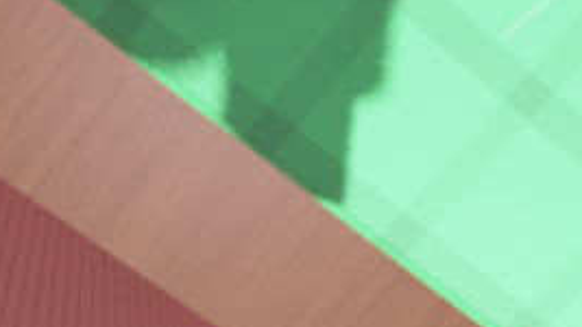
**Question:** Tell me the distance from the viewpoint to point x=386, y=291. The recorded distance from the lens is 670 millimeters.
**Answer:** 670 millimeters

